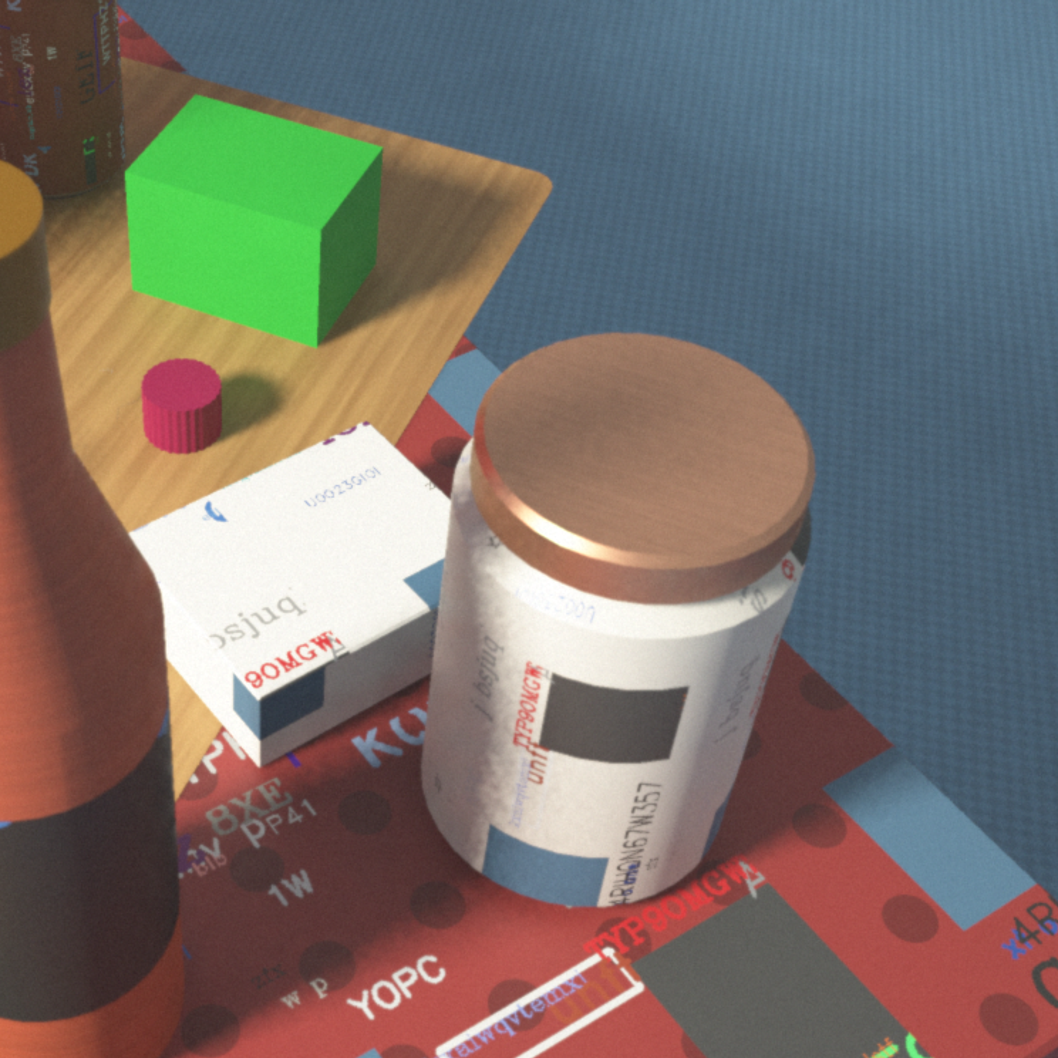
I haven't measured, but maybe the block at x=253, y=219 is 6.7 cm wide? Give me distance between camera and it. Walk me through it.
Real span ≈ 8.9 cm
Edges: (125, 183), (375, 255)
Span in pixels = sqrt((375 - 125)^2 + (255 - 183)^2) = 260 px
Focal length ≈ 1840 px
Depth = focal length * real span / span in pixels = 1840 * 8.9 / 260 = 63.0 cm
